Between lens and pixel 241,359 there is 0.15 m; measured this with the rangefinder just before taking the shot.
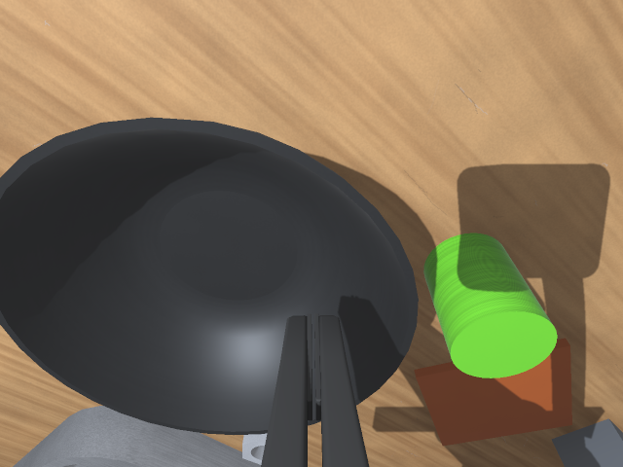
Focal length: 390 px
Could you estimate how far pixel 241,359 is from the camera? 0.15 m
